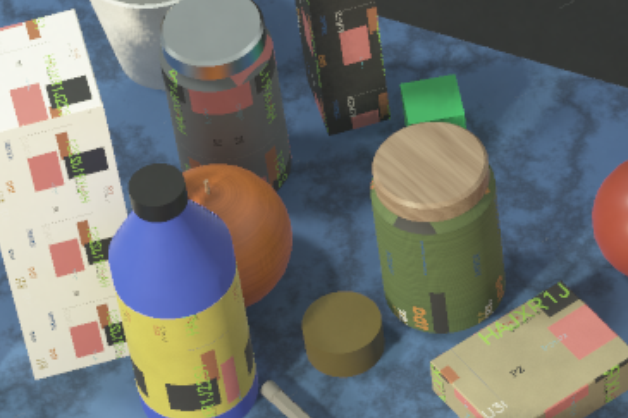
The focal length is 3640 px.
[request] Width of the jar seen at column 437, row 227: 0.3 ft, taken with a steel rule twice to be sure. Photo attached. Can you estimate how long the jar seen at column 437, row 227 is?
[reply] roughly 0.6 ft
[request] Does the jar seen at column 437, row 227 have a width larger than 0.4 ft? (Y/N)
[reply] N
